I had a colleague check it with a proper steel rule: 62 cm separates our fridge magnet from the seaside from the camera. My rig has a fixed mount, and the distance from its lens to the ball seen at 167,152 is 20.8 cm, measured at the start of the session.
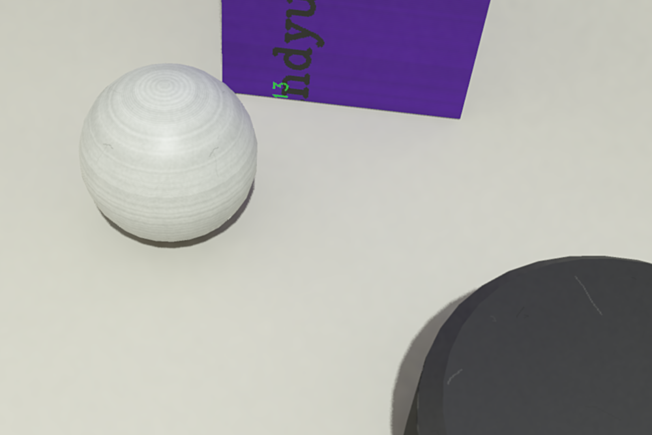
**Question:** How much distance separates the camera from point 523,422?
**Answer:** 17.3 cm.

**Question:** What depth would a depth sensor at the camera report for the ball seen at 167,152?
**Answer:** 20.8 cm.

